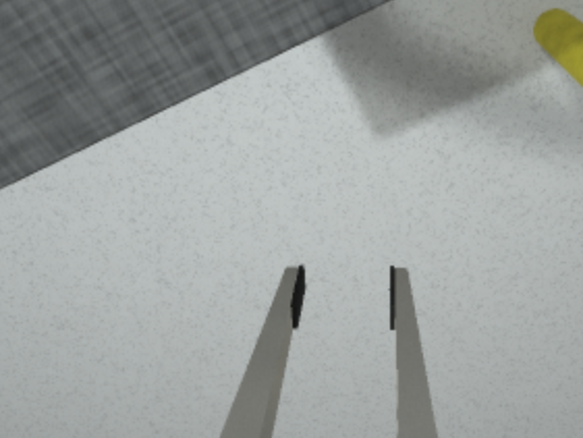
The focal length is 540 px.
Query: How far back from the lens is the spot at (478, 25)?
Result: 112 cm
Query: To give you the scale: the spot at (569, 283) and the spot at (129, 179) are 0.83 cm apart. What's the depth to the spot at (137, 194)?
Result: 150.2 cm
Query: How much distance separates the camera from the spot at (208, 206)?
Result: 149.2 cm
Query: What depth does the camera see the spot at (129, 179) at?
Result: 148.1 cm
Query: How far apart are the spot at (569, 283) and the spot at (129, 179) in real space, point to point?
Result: It looks closer to 122.3 cm, so I'd double-check that 0.83 cm.
